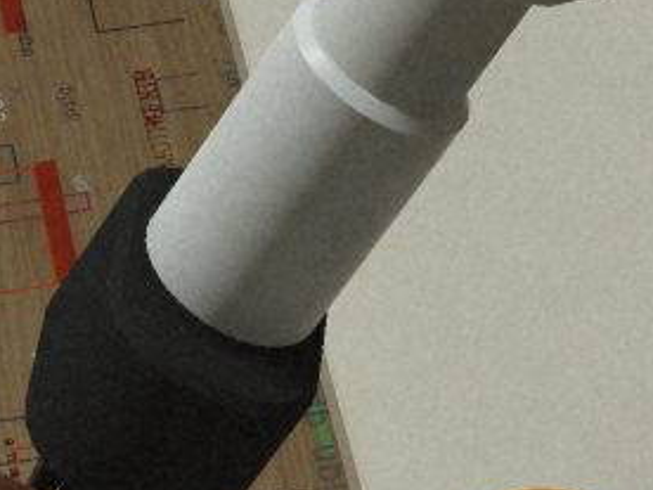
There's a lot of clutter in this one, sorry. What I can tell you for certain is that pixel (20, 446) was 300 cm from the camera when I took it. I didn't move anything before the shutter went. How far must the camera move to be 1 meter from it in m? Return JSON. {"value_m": 2}
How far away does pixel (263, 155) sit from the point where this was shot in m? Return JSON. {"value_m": 1.086}
